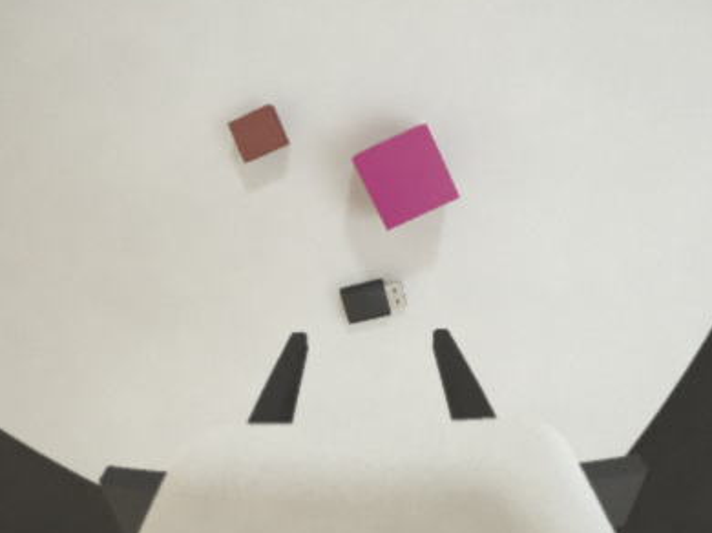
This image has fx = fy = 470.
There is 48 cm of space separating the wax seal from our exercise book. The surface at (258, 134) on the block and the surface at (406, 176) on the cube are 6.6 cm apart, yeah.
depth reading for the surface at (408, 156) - 17.7 cm
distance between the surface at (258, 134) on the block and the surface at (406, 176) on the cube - 6.6 cm
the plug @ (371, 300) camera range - 22 cm
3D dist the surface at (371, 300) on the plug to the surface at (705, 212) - 18.7 cm
